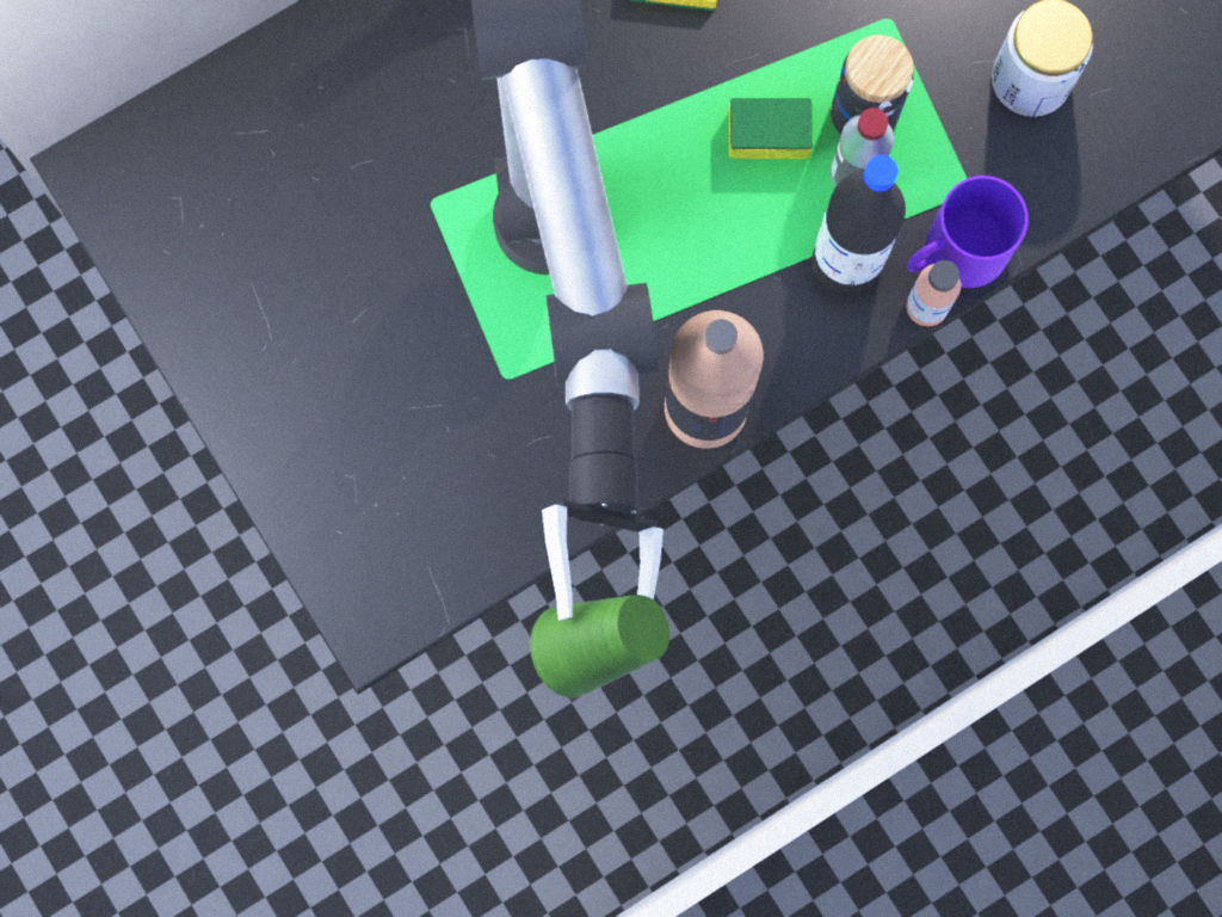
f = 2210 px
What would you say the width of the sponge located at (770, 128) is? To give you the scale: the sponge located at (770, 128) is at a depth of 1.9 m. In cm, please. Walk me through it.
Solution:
Distance ≈ 190.0 cm (given)
Edge pixels: (729, 128), (812, 128)
Size in pixels = 812 − 729 = 83 px
True size = distance × size in pixels / focal length = 190.0 × 83 / 2210 = 7.1 cm
